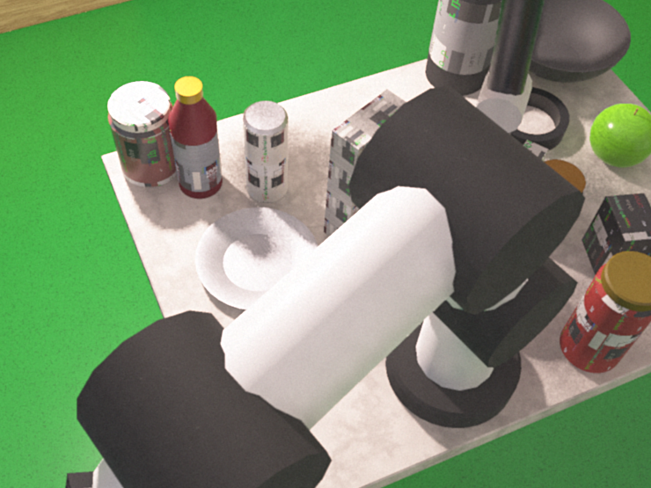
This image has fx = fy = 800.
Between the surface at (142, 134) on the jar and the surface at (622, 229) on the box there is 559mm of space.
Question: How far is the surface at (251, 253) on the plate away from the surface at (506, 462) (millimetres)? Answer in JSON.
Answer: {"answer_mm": 915}

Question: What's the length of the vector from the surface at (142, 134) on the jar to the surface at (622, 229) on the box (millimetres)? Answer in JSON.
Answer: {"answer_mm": 559}

